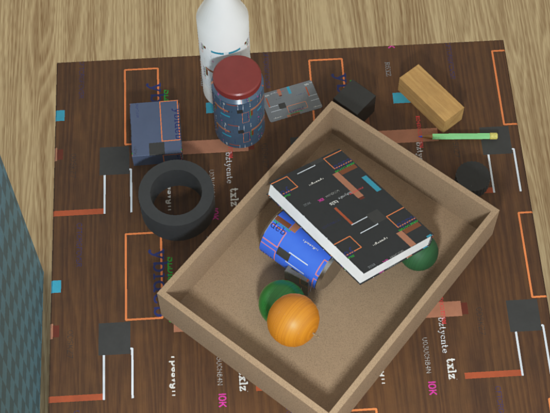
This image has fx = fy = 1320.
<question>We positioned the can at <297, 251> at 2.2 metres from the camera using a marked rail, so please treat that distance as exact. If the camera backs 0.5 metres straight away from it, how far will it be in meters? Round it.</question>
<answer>2.7 metres</answer>
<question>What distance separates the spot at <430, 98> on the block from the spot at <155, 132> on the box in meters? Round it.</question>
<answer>0.5 metres</answer>
